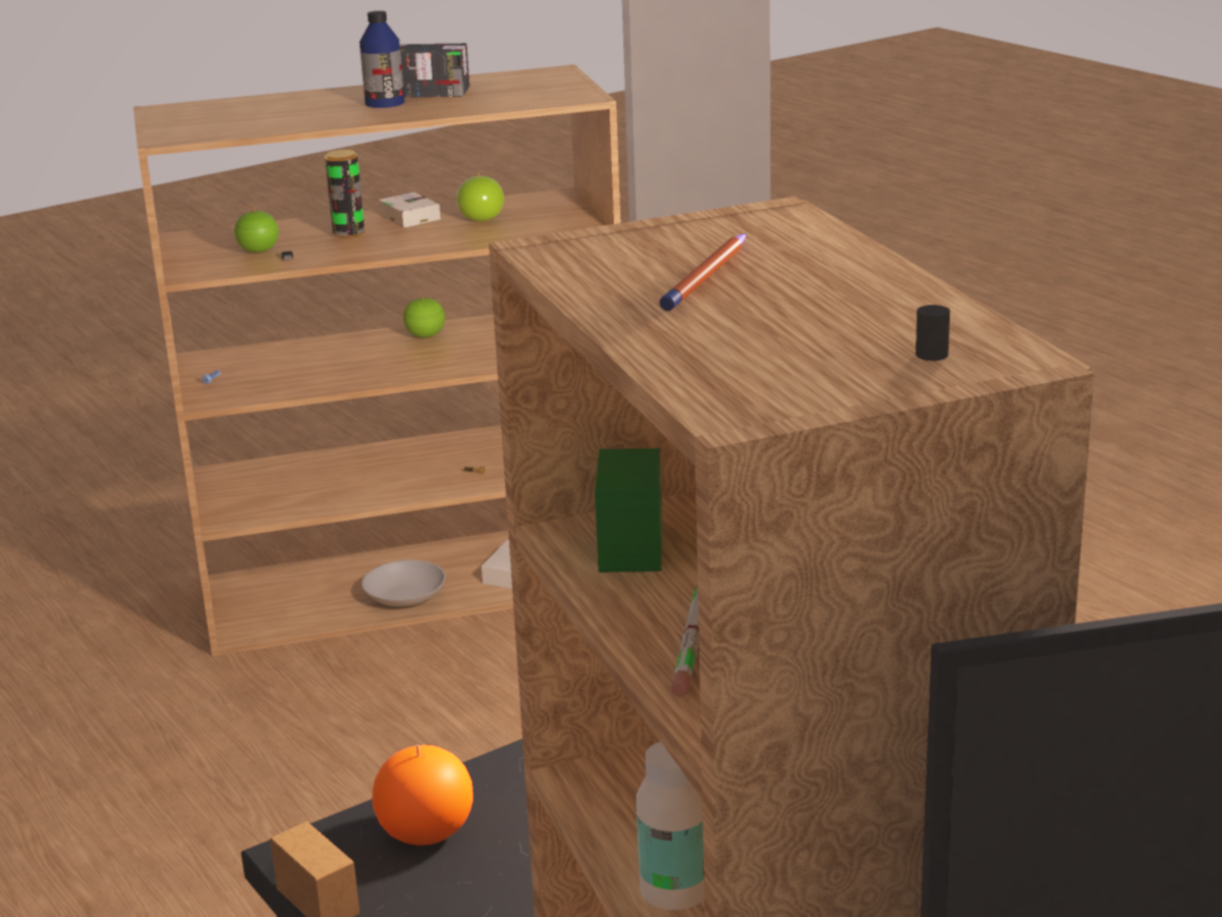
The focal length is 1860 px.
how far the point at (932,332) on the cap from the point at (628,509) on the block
0.257 meters

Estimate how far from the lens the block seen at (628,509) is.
1.105 meters

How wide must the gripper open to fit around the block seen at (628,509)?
0.039 meters

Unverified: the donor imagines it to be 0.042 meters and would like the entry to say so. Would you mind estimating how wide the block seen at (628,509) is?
0.039 meters

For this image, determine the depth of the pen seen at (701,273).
1.033 meters

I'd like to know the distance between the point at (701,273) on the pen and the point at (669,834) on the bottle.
0.331 meters

